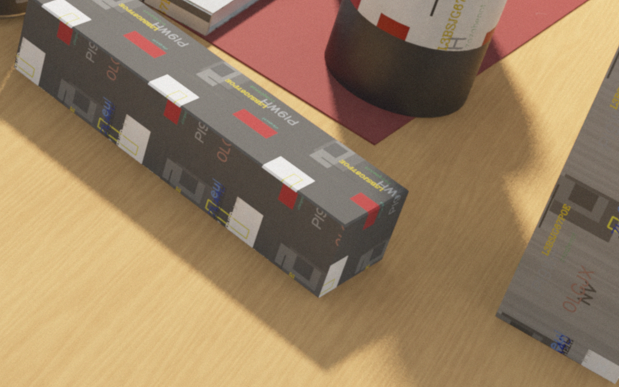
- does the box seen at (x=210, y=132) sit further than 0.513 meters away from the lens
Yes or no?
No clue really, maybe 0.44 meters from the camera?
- Yes.
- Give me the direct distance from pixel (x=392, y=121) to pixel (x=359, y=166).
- Estimated: 0.113 meters.
